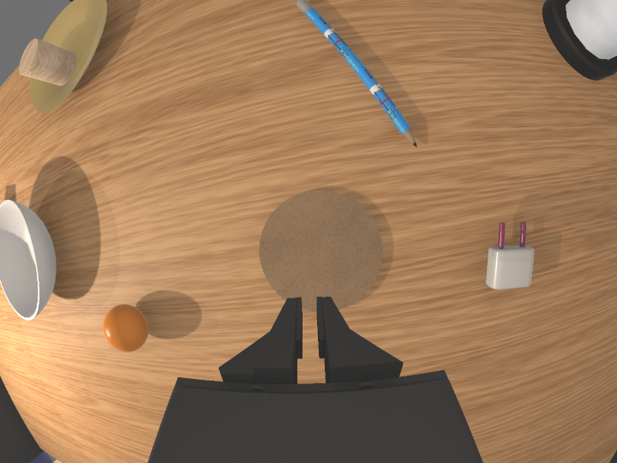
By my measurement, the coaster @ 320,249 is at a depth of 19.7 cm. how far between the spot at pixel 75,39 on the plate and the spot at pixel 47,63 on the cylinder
approx. 6.3 cm
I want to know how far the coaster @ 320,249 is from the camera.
19.7 cm
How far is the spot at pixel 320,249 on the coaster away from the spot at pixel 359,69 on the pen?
approx. 12.5 cm
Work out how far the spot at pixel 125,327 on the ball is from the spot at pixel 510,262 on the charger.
approx. 29.2 cm
